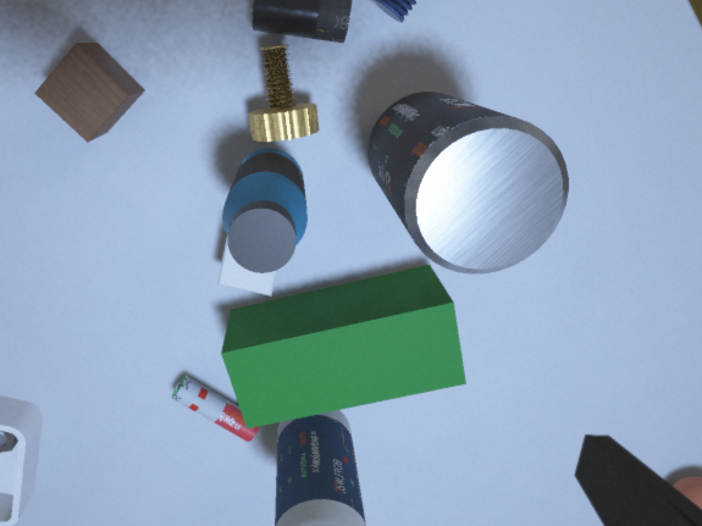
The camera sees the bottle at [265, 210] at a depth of 0.23 m.
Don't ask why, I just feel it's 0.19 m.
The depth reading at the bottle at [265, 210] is 0.23 m.
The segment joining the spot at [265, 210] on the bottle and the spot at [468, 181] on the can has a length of 0.08 m.
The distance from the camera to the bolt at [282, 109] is 0.3 m.
